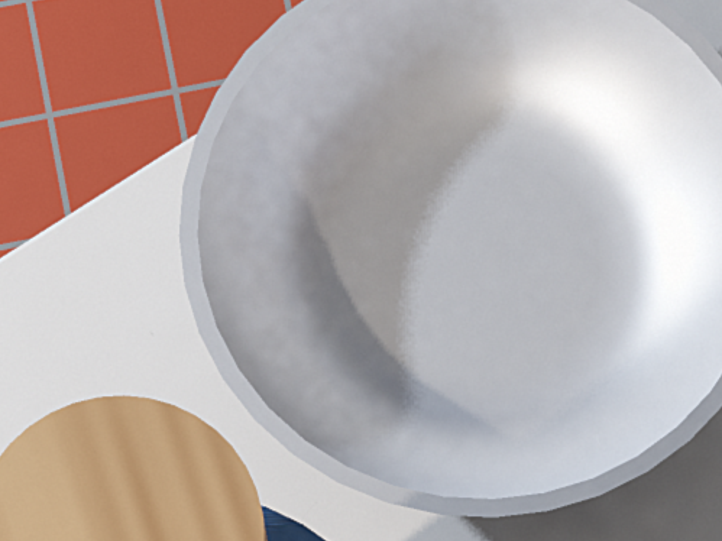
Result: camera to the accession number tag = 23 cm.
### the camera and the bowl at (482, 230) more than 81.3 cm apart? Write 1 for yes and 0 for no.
0

